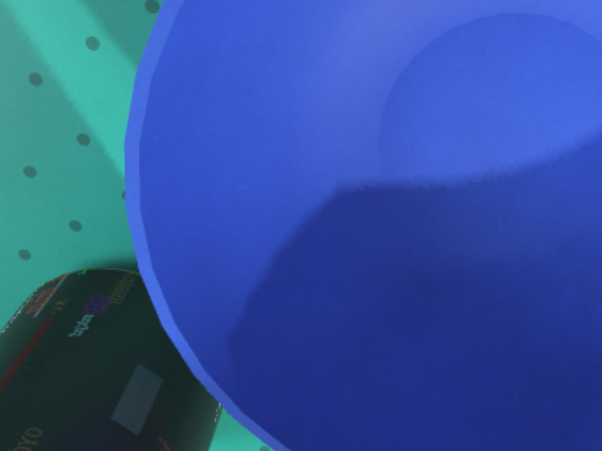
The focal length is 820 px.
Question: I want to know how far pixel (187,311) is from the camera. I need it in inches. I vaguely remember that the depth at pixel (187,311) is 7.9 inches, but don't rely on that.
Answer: approx. 7.7 inches

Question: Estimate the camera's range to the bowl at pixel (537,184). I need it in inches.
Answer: approx. 8.5 inches

